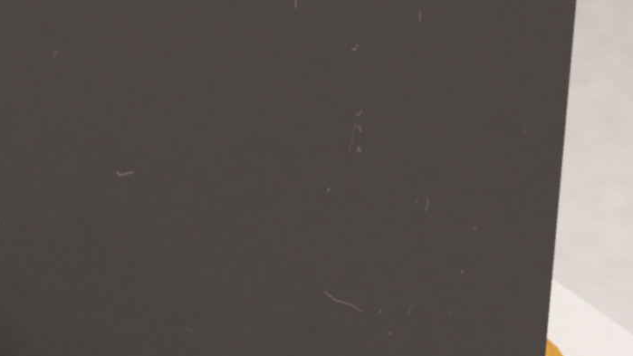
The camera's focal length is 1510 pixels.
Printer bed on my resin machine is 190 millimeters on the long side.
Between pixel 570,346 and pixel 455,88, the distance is 390 millimeters.
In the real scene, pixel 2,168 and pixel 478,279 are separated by 244 millimeters, point to point.
